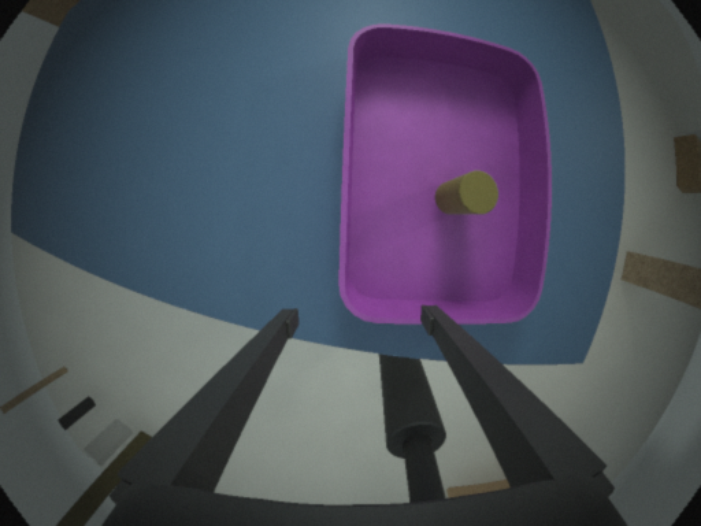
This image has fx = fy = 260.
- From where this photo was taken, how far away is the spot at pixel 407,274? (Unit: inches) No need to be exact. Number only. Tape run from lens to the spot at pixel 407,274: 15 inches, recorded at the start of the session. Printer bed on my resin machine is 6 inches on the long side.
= 15
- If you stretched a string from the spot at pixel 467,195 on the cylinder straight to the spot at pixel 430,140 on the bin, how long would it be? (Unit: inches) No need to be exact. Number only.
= 6
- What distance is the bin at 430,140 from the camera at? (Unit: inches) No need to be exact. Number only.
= 14
